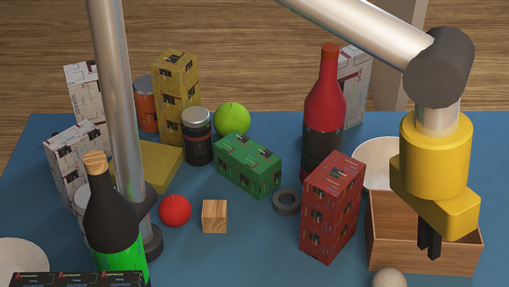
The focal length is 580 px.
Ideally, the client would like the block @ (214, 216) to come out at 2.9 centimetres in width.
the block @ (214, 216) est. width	4.5 centimetres
